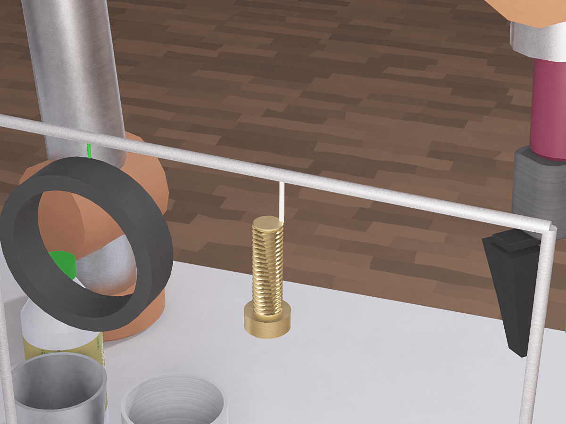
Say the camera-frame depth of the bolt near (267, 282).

63.9 centimetres

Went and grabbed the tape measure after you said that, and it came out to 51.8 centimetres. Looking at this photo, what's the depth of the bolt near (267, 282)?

51.8 centimetres

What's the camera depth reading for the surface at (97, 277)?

92.9 centimetres

